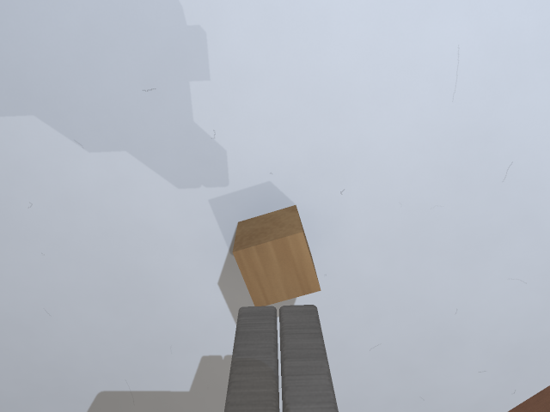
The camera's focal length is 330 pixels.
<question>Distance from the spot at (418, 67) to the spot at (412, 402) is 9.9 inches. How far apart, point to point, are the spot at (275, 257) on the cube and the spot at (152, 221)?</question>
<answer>about 3.2 inches</answer>
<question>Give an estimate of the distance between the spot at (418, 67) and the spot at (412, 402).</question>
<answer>9.9 inches</answer>
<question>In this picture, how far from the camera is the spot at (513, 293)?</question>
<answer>about 8.8 inches</answer>
